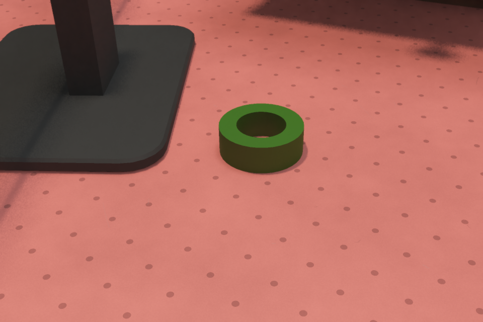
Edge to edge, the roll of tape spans 2.1 inches.
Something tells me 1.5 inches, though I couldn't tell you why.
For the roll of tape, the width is 2.1 inches.
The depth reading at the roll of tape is 14.1 inches.
